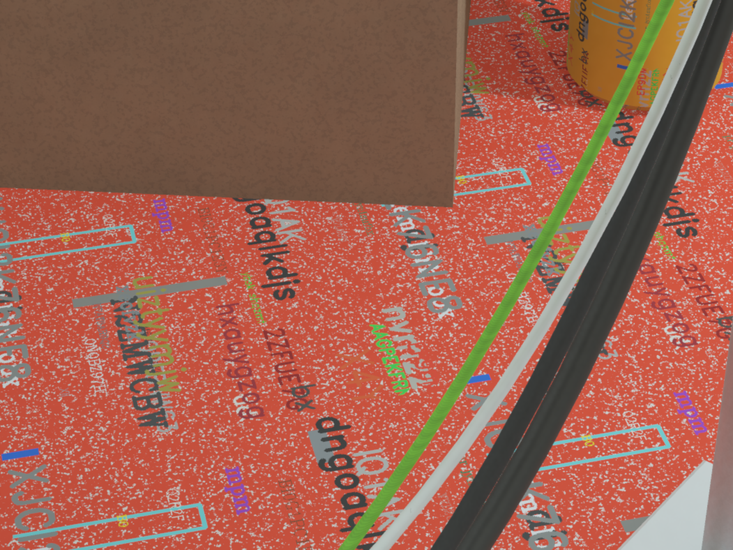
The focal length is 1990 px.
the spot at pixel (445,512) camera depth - 767 millimeters.
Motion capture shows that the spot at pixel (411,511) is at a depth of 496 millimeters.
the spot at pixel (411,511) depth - 496 millimeters.
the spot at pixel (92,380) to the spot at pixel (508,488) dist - 331 millimeters.
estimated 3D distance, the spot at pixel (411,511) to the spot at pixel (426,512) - 273 millimeters.
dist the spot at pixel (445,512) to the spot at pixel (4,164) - 297 millimeters.
